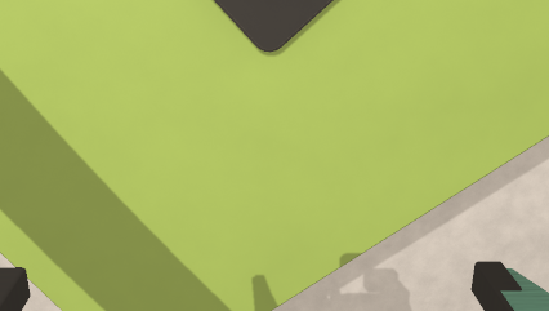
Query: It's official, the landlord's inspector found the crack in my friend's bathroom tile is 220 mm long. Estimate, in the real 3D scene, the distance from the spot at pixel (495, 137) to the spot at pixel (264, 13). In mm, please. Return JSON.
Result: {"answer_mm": 167}
